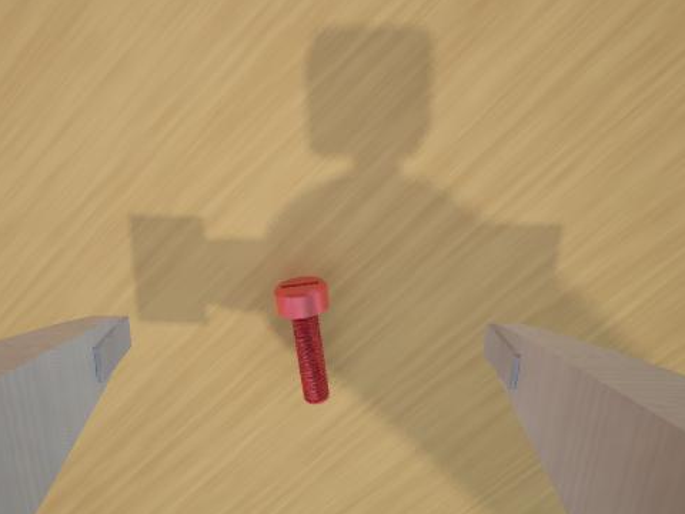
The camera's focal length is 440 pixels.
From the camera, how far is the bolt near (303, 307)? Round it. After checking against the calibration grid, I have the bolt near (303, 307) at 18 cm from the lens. 18 cm
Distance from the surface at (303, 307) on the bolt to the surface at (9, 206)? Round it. 14 cm
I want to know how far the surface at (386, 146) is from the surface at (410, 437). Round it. 15 cm
